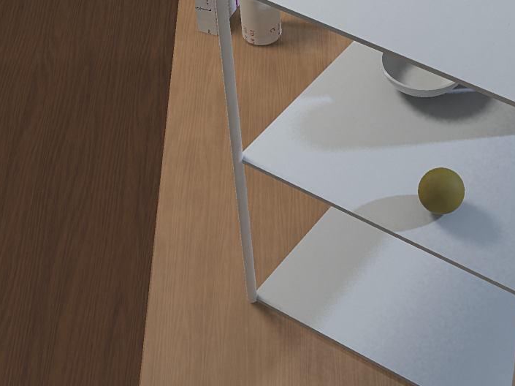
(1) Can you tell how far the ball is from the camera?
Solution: Approx. 1.096 m.
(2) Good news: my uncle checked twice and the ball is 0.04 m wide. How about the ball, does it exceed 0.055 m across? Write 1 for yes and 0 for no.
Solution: 0
